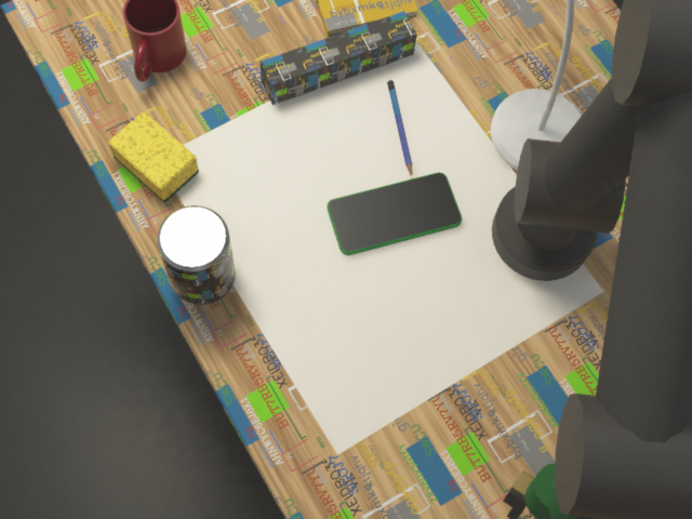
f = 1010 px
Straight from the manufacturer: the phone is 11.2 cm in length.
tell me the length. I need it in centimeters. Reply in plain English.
It's 11.2 cm long.
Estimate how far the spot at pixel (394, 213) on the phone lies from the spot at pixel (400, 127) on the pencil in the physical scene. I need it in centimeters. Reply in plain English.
I get 8.7 cm.
